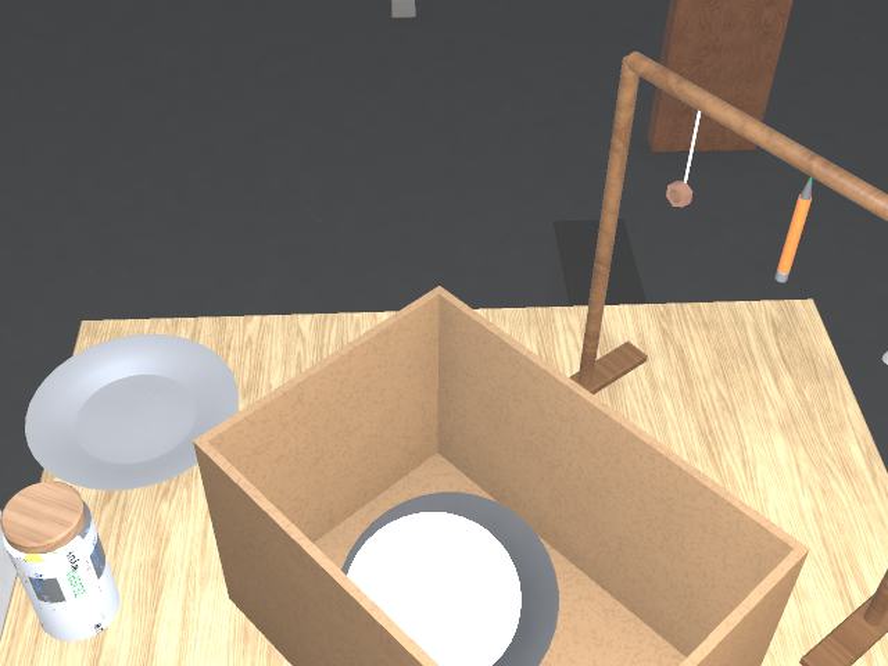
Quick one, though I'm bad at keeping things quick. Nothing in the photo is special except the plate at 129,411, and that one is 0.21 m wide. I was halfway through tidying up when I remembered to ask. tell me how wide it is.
0.21 m

